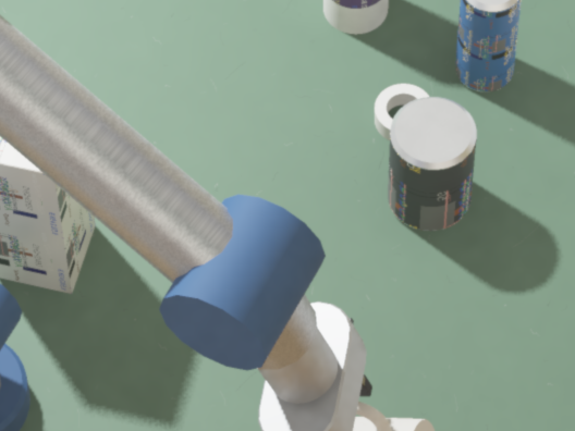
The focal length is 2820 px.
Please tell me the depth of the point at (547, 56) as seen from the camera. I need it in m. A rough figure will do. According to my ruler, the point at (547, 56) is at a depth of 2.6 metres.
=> The range from the camera to the point at (547, 56) is 2.6 metres.
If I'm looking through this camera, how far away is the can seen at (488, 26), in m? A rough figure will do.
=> The camera is separated from the can seen at (488, 26) by 2.5 metres.
